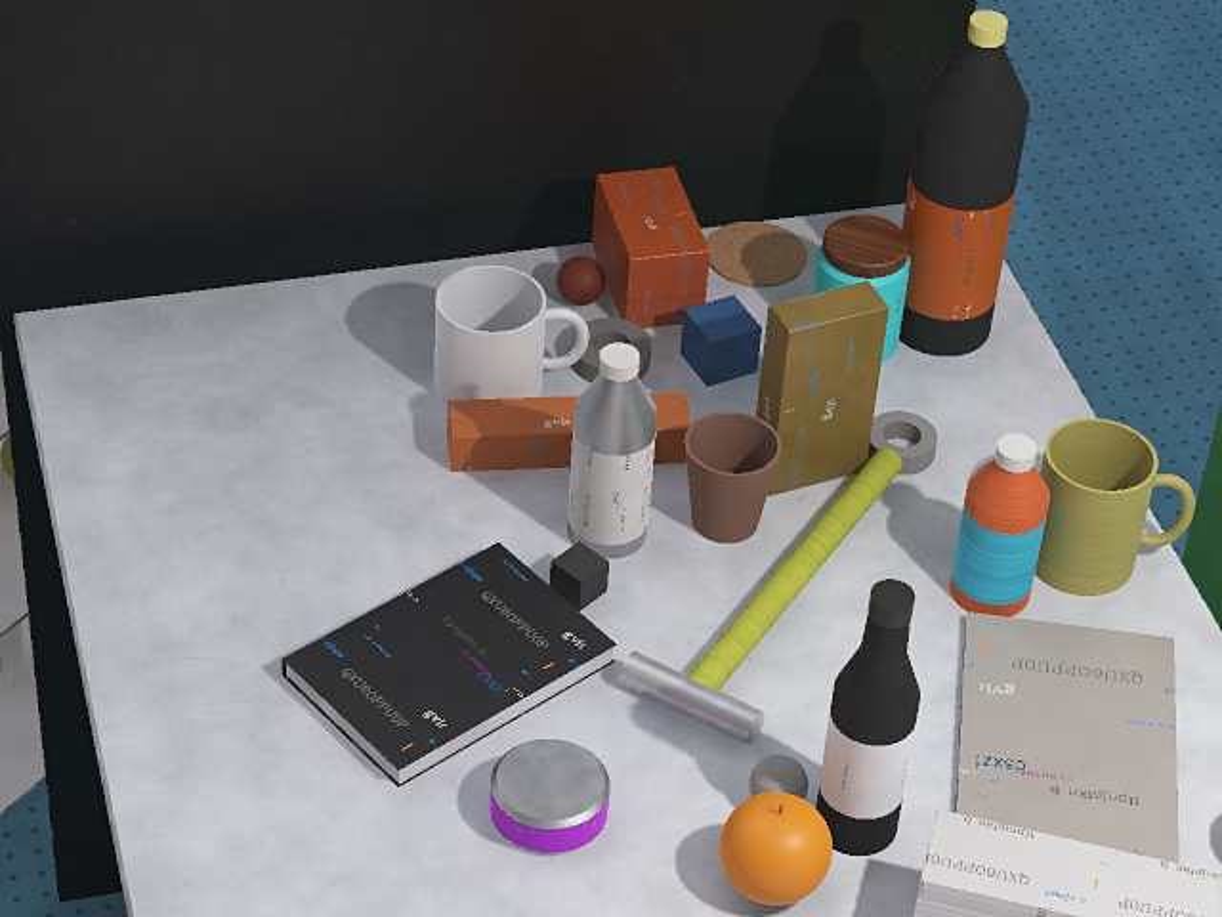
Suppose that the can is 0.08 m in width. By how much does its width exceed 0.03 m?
That comes to 0.05 m.
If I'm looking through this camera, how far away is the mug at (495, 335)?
2.35 m from the camera.
